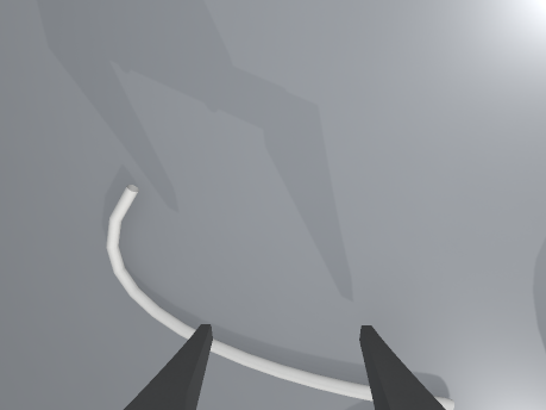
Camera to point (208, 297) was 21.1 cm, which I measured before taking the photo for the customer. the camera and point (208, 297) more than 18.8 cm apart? yes
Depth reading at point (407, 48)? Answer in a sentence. The camera is 14.2 cm from point (407, 48).
